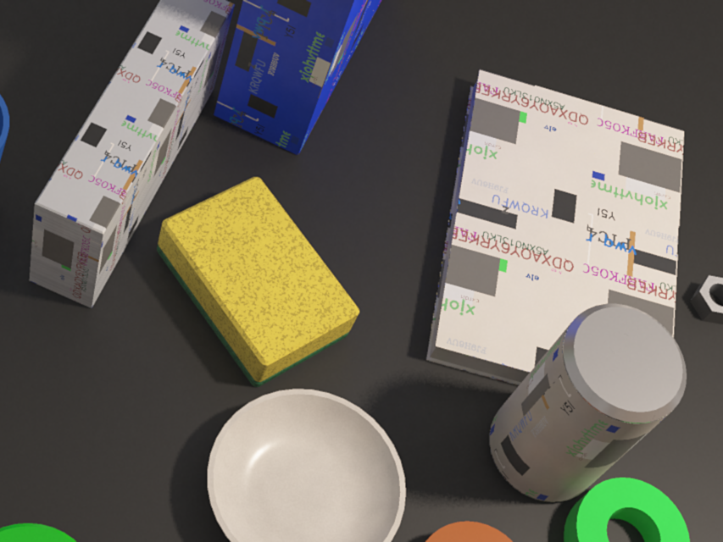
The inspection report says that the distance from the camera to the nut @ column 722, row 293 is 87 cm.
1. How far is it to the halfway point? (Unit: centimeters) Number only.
43.5
